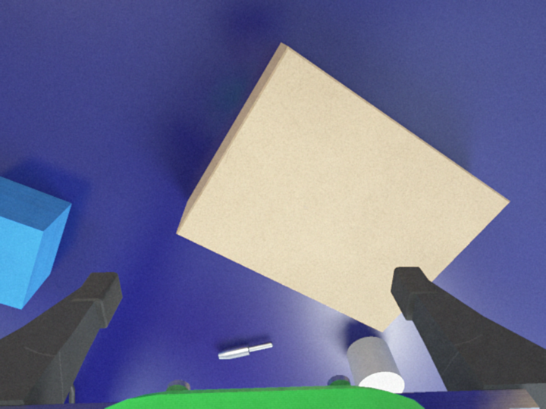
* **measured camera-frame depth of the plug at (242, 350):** 10.6 inches
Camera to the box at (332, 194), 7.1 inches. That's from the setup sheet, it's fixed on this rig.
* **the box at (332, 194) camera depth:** 7.1 inches
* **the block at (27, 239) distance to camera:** 7.4 inches
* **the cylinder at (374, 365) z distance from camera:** 10 inches
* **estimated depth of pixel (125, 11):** 6.9 inches
